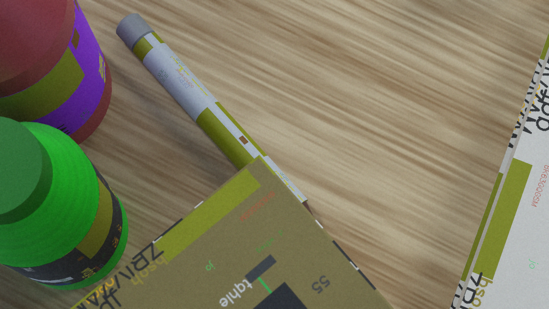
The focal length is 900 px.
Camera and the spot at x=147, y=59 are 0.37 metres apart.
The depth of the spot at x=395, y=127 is 0.374 metres.
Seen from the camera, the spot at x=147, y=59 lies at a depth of 0.37 metres.
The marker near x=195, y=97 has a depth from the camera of 0.364 metres.
